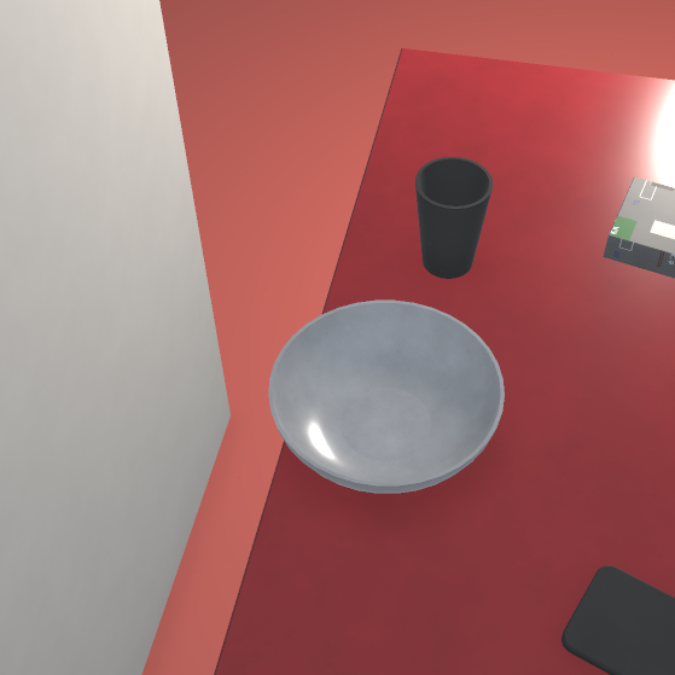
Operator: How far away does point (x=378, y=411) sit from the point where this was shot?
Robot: About 863 mm.
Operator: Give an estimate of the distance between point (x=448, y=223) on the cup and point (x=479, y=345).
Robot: About 118 mm.
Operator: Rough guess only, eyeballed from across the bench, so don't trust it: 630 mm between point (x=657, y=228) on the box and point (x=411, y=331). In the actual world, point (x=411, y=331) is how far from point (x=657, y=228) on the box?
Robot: About 257 mm.
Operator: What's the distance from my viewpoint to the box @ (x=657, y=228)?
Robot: About 961 mm.
